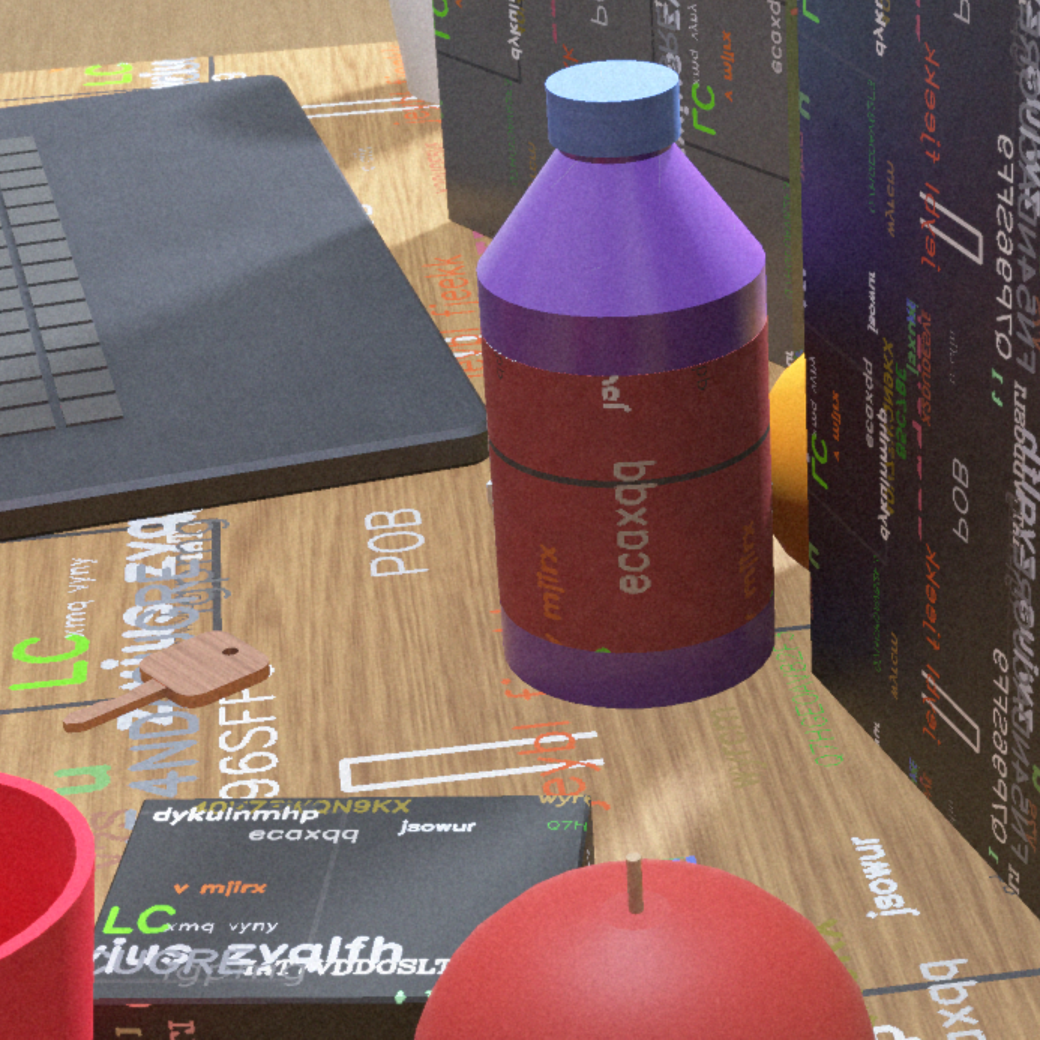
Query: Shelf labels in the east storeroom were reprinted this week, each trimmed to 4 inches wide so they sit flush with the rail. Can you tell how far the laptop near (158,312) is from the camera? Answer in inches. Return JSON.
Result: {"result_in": 34.8}
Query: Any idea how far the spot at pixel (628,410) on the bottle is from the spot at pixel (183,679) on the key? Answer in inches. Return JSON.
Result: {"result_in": 5.2}
